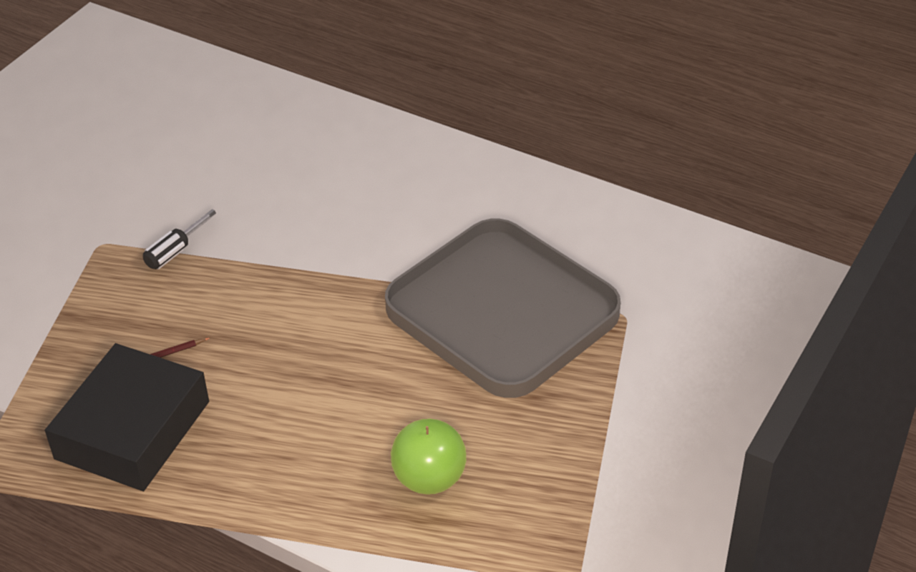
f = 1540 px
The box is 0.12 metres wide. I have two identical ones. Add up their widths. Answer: 0.24 metres
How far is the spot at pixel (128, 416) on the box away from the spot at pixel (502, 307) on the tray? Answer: 0.44 metres
